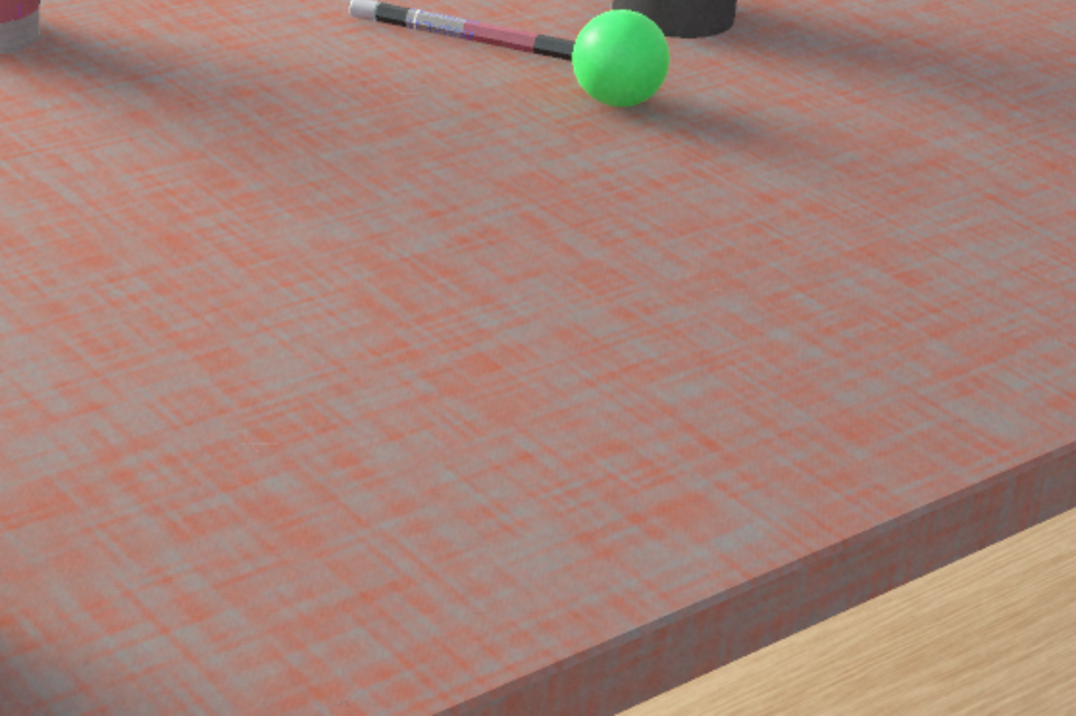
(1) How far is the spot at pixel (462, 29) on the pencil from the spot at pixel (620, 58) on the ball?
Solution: approx. 10.7 cm
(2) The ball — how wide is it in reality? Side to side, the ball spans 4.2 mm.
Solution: It looks closer to 4.2 cm, so I'd double-check that 4.2 mm.
